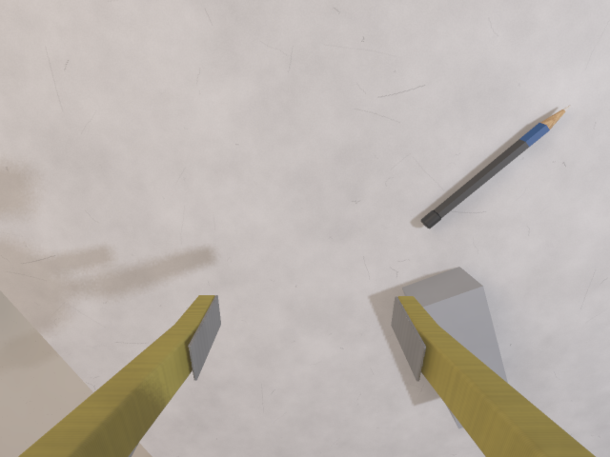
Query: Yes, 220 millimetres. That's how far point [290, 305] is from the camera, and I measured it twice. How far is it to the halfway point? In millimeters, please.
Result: Going by the figure you gave, it's 110 millimetres.
